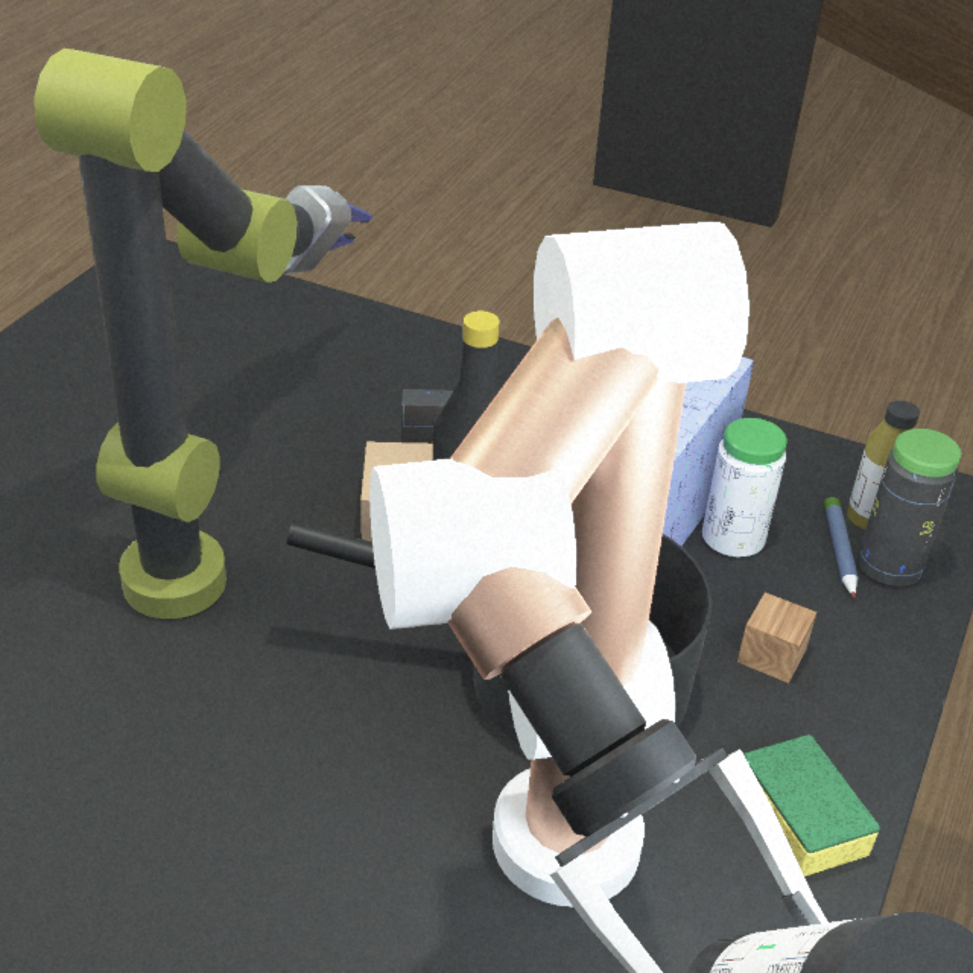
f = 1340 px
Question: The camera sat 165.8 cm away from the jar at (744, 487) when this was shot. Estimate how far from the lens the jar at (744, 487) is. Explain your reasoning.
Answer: Depth = 165.8 cm (from the question)
There's nothing to calculate: the depth is 165.8 cm.
